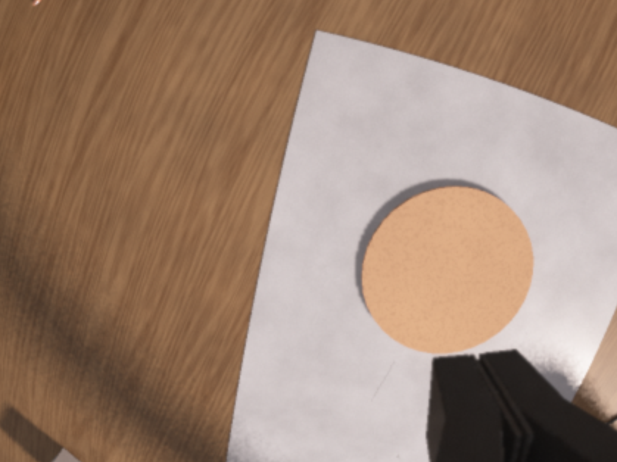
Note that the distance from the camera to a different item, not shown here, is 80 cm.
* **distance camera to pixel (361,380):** 26.7 cm
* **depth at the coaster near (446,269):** 24 cm
